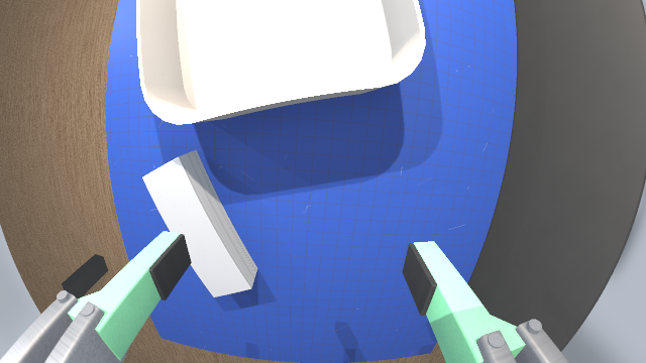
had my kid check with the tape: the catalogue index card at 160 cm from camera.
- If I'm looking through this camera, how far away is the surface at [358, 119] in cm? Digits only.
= 23.3
